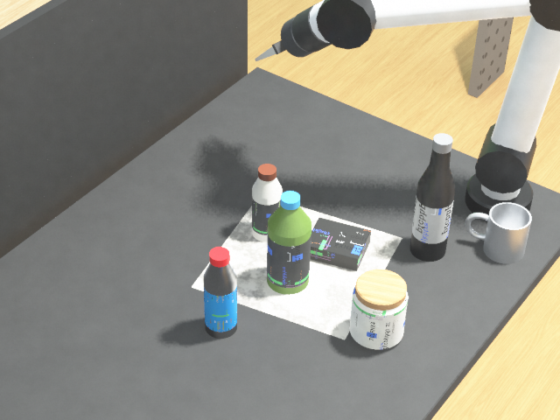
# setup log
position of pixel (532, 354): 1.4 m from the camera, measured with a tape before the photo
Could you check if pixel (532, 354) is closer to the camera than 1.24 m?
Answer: No
